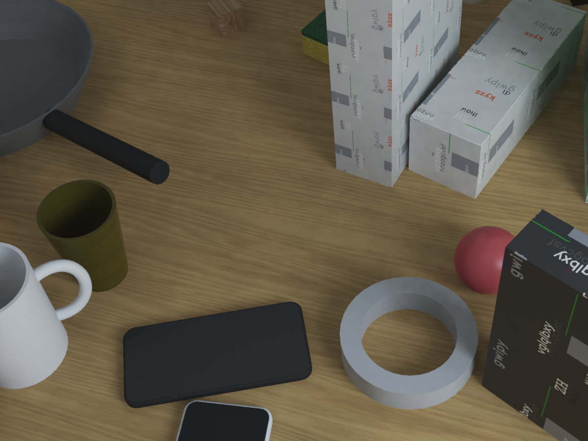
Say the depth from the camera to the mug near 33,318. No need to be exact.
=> The range from the camera to the mug near 33,318 is 66 centimeters.
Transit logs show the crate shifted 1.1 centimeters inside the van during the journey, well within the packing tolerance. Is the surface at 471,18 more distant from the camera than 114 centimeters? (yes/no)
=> No
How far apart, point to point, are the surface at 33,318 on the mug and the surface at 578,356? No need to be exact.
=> From the surface at 33,318 on the mug to the surface at 578,356 it is 40 centimeters.
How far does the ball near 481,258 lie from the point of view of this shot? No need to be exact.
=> The z-distance from the camera to the ball near 481,258 is 69 centimeters.
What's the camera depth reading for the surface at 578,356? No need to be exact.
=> The camera depth at the surface at 578,356 is 55 centimeters.
